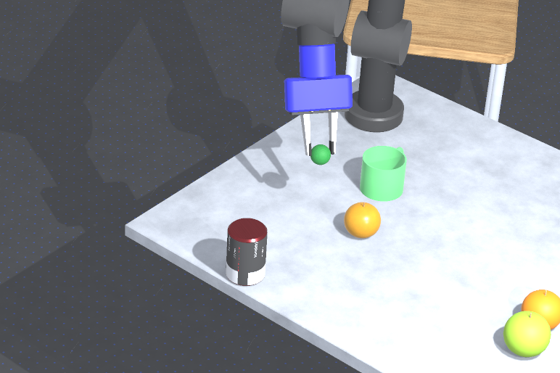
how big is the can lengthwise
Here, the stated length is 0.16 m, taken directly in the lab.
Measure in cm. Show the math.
True size = 16.0 cm (as stated)
There's nothing to calculate: the length is 16.0 cm.
